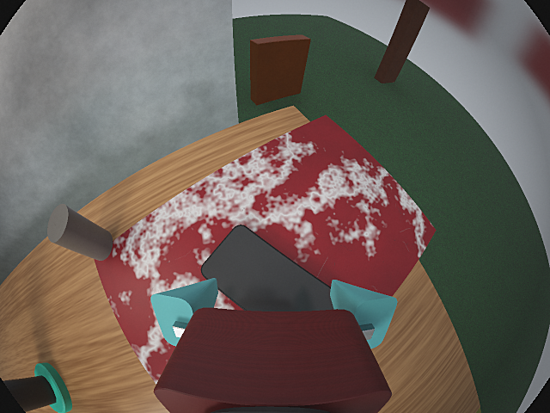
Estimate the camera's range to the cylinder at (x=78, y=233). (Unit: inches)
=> 5.3
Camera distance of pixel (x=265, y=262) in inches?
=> 7.8
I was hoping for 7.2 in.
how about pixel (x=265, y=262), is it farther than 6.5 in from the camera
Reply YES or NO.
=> YES
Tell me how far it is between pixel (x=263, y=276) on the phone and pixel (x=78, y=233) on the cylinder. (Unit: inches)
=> 8
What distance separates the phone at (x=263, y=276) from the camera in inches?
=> 7.5
